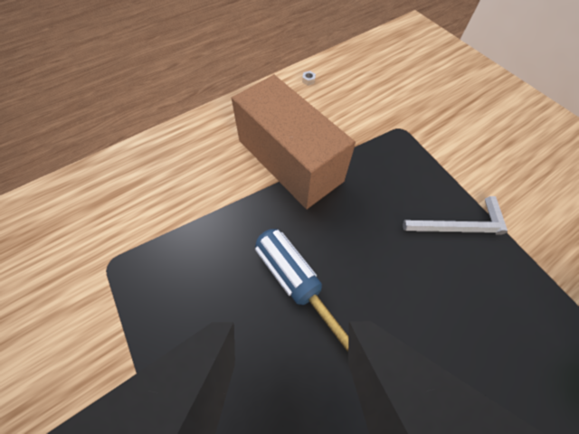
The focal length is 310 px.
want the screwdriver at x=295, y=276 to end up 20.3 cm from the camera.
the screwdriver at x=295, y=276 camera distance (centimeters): 20.5
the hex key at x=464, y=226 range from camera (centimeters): 24.1
